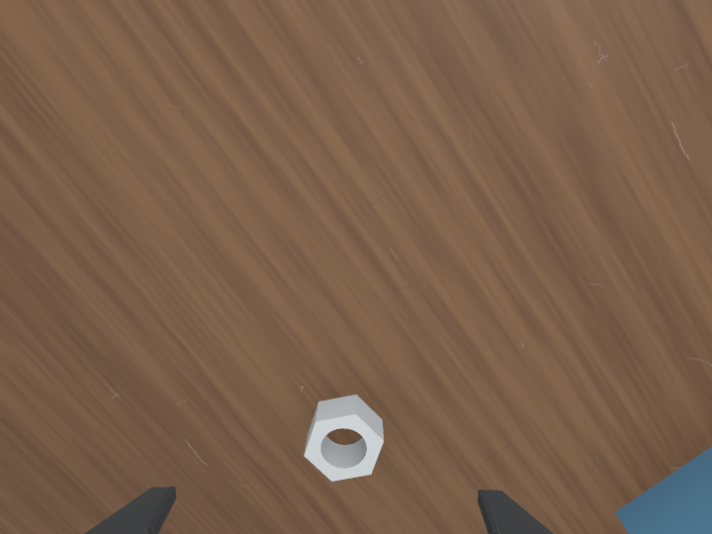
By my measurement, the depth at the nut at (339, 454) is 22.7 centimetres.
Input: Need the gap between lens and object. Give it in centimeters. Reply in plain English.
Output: It's 22.7 centimetres away.
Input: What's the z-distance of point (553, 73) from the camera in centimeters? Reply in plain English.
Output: The depth is 18.8 centimetres.
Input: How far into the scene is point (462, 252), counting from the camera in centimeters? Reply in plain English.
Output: The depth is 20.8 centimetres.
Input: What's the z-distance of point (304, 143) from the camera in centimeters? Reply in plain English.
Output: The depth is 19.7 centimetres.
